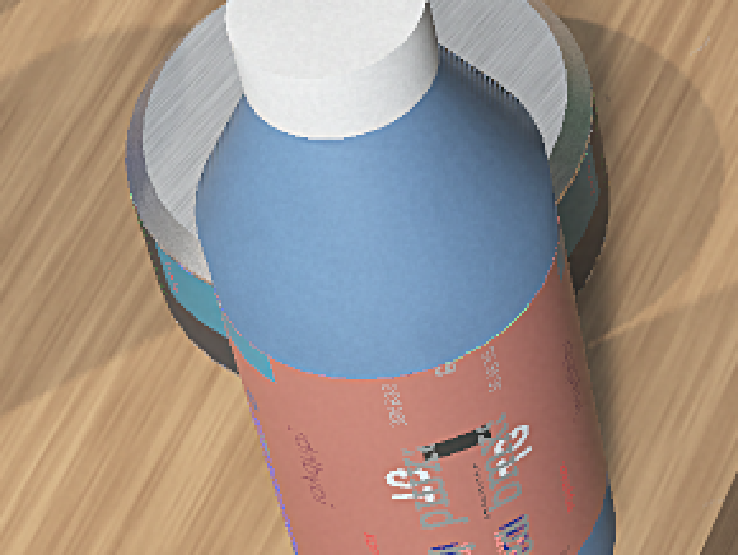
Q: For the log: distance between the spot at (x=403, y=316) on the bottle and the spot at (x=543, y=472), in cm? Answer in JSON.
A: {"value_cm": 5.4}
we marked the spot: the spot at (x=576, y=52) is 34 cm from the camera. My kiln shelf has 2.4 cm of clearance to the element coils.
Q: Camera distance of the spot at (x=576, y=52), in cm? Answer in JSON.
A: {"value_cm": 34}
